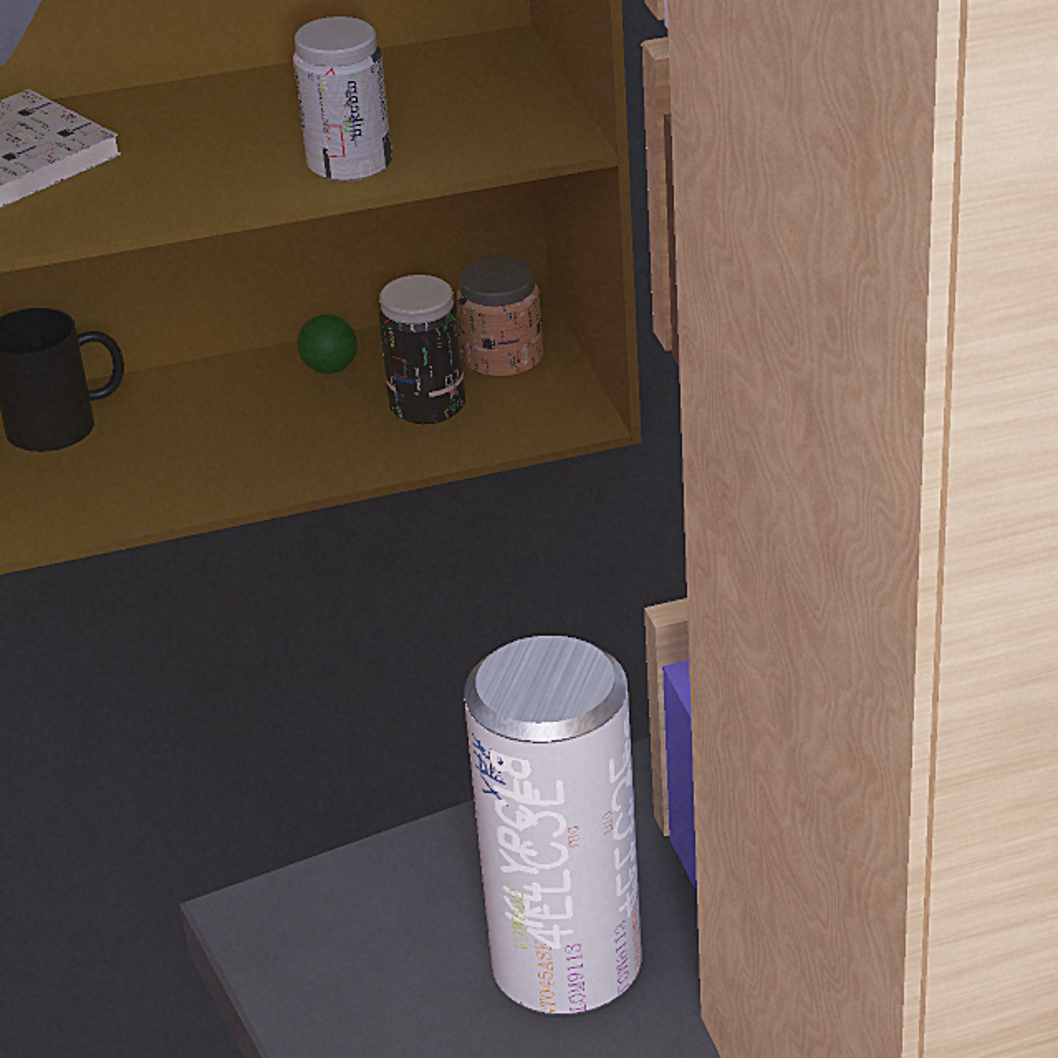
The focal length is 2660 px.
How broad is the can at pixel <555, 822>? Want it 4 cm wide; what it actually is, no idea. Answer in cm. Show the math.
Depth: about 88.5 cm
Opposite edges: (478, 831), (633, 818)
Apparent size = sqrt((633 - 478)^2 + (831 - 818)^2) = 156 px
True size = depth * apparent size / focal length = 88.5 * 156 / 2660 = 5.2 cm
